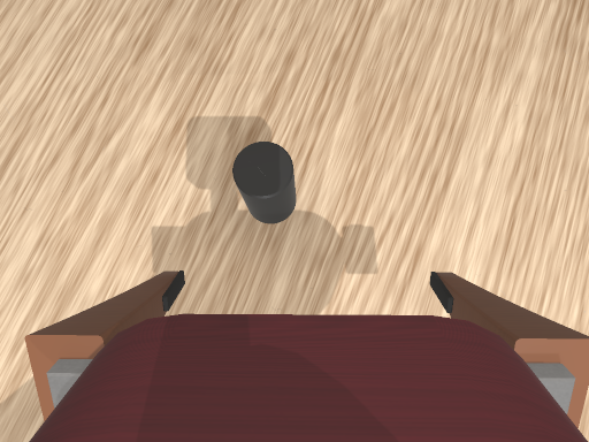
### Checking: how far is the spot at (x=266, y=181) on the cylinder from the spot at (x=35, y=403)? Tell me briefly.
~205 mm

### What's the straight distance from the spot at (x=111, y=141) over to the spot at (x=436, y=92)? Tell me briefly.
Approximately 244 mm.

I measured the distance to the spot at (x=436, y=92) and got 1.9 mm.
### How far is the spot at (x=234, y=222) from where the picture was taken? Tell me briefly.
About 294 mm from the camera.

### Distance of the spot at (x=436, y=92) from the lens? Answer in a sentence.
I think there's been a mix-up: it looks like 315 mm, not 1.9 mm.

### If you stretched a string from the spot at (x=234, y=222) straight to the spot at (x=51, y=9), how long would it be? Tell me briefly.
Around 238 mm.

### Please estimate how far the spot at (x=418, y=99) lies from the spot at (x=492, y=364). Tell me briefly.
About 276 mm, straight-line.

